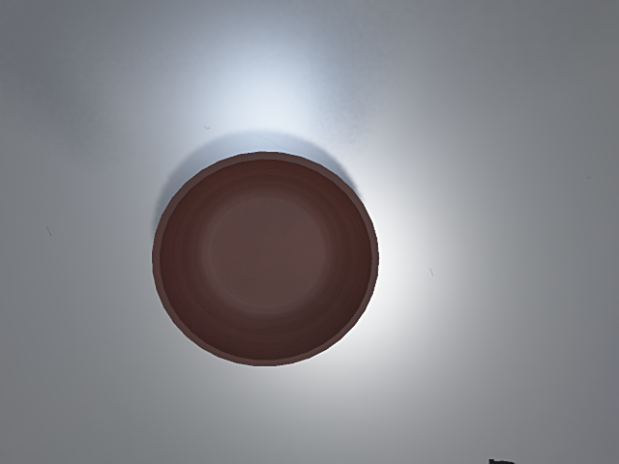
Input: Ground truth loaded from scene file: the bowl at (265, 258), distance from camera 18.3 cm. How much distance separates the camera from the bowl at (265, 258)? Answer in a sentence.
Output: The depth of the bowl at (265, 258) is 18.3 cm.
